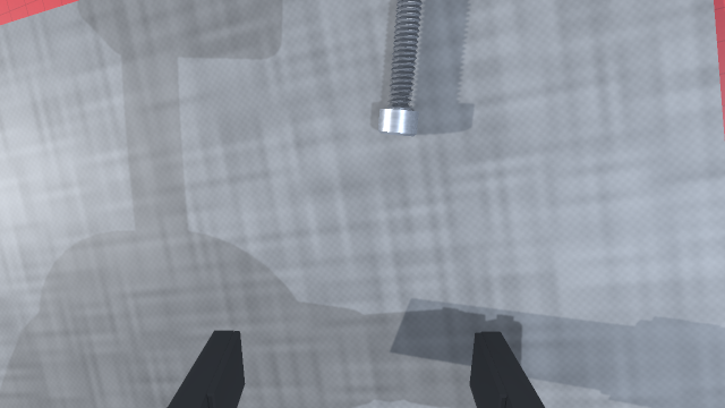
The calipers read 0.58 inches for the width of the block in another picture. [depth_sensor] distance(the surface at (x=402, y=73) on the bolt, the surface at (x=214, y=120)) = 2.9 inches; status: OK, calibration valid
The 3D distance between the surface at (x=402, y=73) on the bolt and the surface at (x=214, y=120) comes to 2.9 inches.
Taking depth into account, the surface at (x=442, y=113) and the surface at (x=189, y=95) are 3.7 inches apart.
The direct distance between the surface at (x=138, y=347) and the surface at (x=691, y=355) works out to 8 inches.
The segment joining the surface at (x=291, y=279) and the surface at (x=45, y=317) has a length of 4.8 inches.
